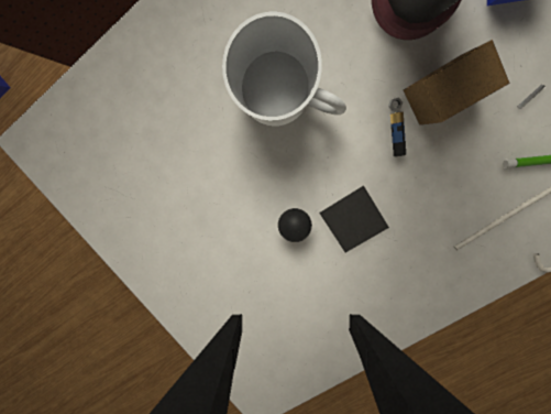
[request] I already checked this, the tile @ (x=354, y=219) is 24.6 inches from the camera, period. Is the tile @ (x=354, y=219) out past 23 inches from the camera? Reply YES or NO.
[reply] YES.
